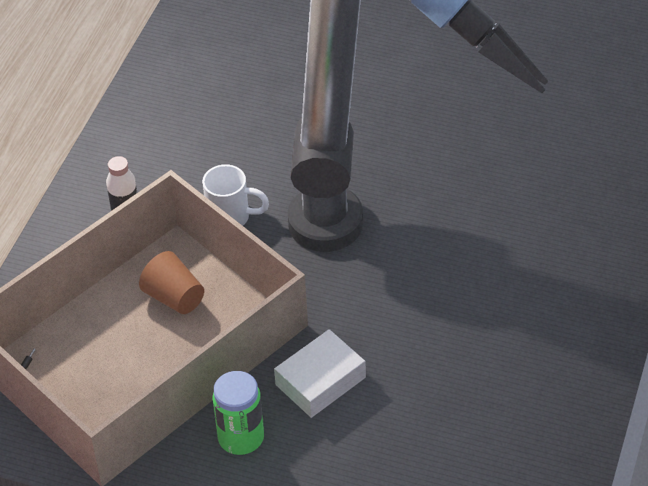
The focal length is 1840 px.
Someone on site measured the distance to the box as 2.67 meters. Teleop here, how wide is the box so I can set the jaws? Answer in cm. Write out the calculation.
Distance from the camera ≈ 267.0 cm, as given
Edges: (288, 396), (351, 349)
Span in the image = √((351 - 288)² + (396 - 349)²) = 79 px
True span = distance from the camera · span in the image / focal length = 267.0 · 79 / 1840 = 11.5 cm
